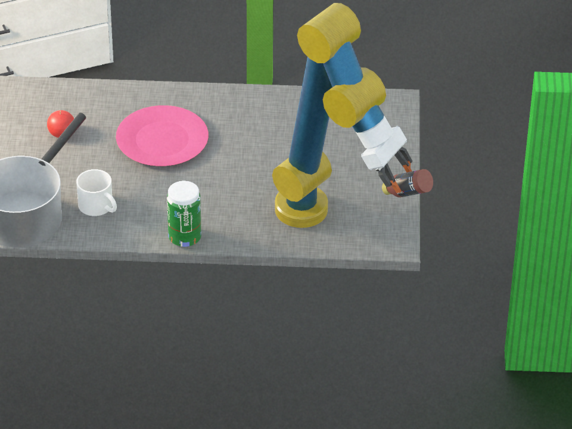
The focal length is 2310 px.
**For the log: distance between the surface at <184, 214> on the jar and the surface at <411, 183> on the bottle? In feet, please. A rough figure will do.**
2 feet.

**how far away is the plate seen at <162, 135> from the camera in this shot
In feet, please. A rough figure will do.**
19 feet.

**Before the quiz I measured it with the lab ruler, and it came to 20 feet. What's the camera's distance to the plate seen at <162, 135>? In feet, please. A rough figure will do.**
20 feet.

